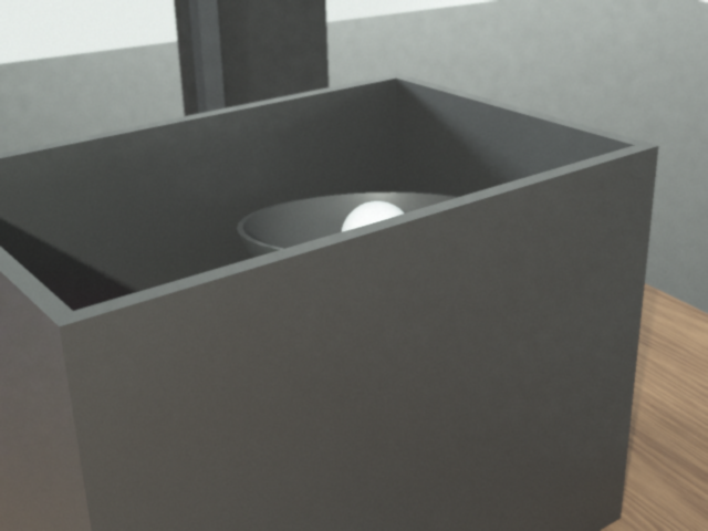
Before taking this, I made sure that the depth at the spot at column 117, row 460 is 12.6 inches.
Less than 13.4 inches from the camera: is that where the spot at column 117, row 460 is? yes
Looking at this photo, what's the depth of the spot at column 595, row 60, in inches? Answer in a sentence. Relative to the camera, the spot at column 595, row 60 sits at a depth of 155.7 inches.
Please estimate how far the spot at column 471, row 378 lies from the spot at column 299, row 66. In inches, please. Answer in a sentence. The spot at column 471, row 378 and the spot at column 299, row 66 are 85.1 inches apart.
